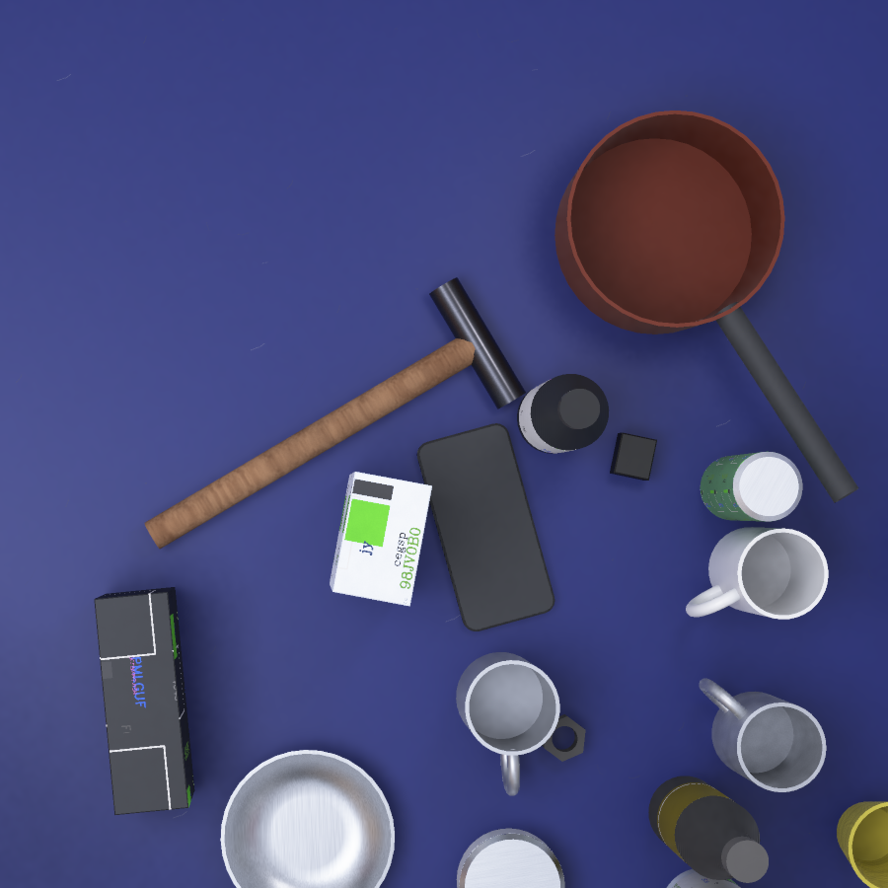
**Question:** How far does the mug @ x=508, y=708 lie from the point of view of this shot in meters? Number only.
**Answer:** 1.67

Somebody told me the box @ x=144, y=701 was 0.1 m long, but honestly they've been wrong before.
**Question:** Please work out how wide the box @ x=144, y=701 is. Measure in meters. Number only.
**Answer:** 0.06

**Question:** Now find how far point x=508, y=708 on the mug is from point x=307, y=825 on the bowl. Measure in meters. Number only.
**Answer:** 0.19

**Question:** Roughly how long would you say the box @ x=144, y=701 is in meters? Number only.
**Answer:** 0.17

